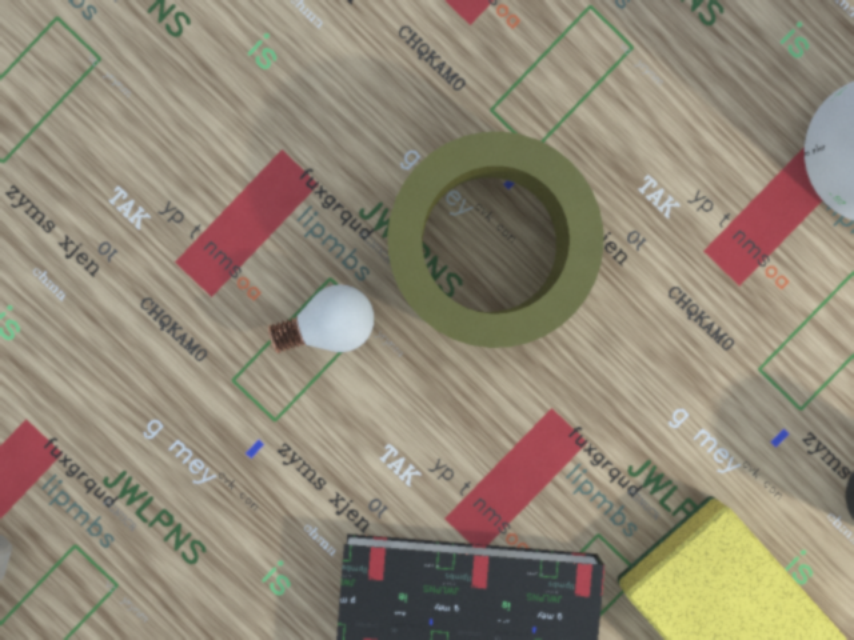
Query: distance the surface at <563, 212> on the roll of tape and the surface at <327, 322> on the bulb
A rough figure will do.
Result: 14 cm
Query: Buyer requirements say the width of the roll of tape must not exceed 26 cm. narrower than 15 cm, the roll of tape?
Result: yes
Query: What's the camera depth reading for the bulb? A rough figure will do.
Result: 47 cm
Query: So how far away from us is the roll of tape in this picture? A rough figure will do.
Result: 46 cm
